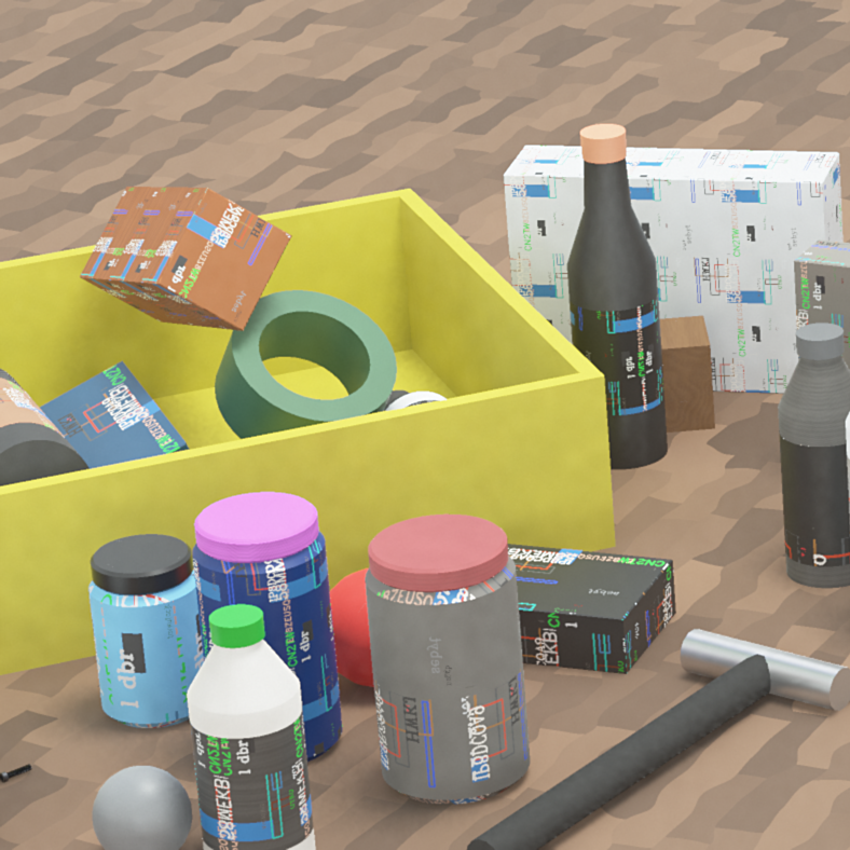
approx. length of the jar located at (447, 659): 0.17 m
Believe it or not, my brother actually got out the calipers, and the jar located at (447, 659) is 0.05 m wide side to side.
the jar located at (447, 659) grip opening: 0.05 m
